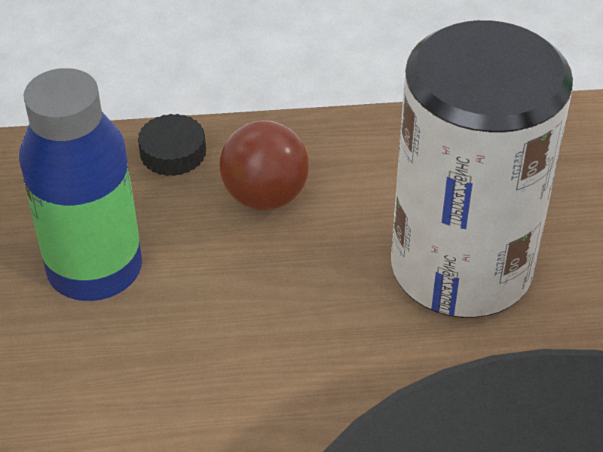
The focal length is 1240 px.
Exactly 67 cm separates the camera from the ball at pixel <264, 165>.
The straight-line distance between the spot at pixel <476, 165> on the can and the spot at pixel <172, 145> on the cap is 22.2 cm.
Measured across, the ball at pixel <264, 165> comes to 4.9 cm.
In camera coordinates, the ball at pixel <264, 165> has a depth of 67 cm.
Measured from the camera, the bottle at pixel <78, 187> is 59.9 cm away.
